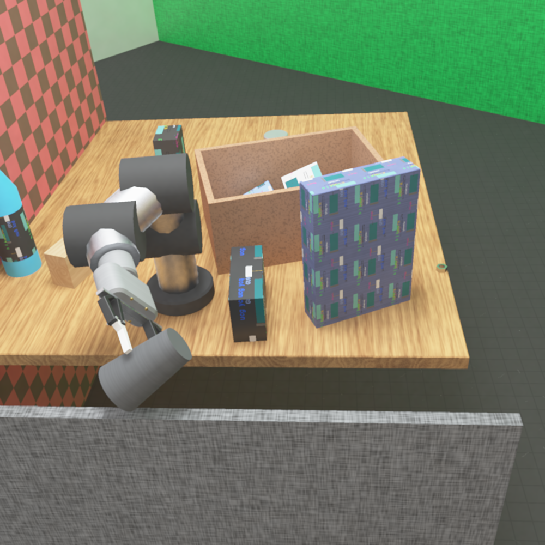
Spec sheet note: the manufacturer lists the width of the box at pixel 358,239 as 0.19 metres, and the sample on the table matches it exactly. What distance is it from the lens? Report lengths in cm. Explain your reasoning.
True size = 19.0 cm (as stated)
Edges: (302, 244), (415, 240)
Apparent size = √((415 - 302)² + (244 - 240)²) = 113 px
Focal length ≈ 630 px
Distance from the camera = focal length × true size / apparent size = 630 × 19.0 / 113 = 105.9 cm
